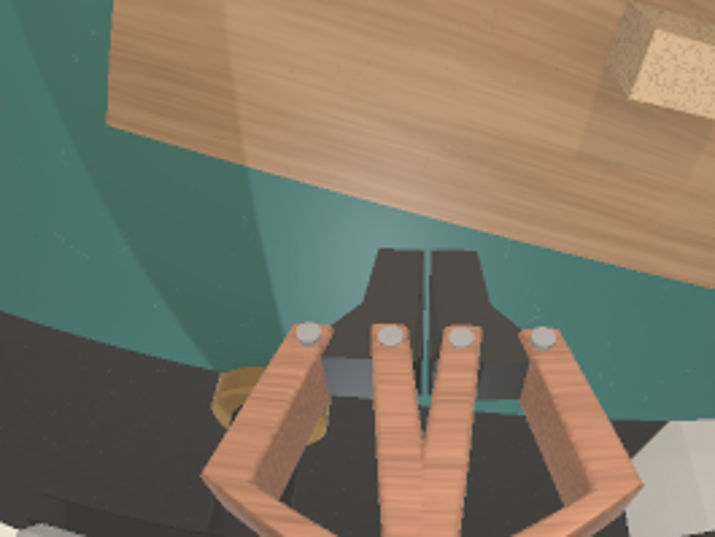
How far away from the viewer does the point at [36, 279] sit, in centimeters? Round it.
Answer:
38 cm
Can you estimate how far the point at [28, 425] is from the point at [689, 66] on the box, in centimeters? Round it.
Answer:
254 cm
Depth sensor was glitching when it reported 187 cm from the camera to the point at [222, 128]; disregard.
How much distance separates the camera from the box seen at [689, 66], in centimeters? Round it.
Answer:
19 cm
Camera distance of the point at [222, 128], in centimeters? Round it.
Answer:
27 cm
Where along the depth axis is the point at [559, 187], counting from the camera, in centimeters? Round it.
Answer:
28 cm
